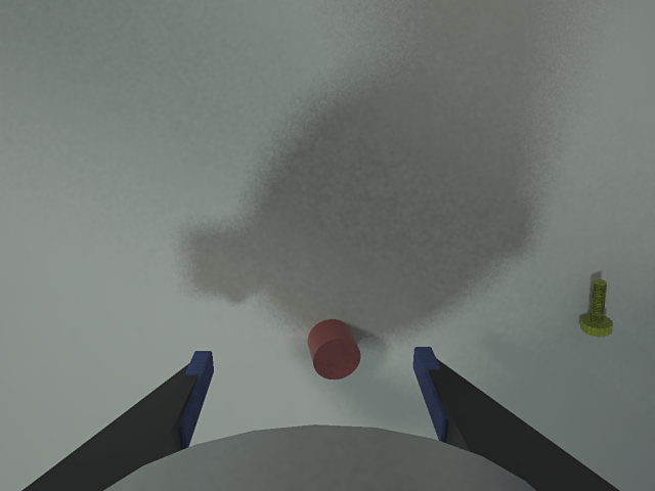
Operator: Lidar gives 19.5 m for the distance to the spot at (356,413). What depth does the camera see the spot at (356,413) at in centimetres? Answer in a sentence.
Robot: I think there's been a mix-up: it looks like 19.5 cm, not 19.5 m.
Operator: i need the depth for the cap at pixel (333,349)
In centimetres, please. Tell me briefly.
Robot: Depth: 16.3 cm.
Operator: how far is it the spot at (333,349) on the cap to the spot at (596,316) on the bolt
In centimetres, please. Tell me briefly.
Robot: approx 11.6 cm
